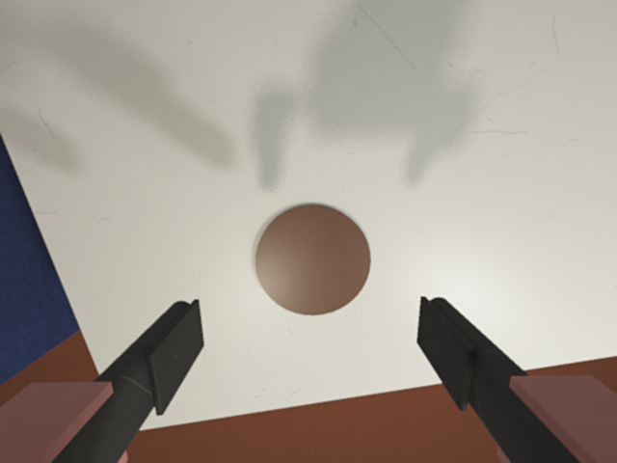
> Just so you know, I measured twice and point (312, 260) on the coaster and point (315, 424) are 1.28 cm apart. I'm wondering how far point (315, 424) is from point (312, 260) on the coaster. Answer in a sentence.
Roughly 1.28 meters. The 1.28 cm figure must have the wrong number or unit.
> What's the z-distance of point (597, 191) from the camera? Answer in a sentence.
Point (597, 191) sits about 0.22 meters away.
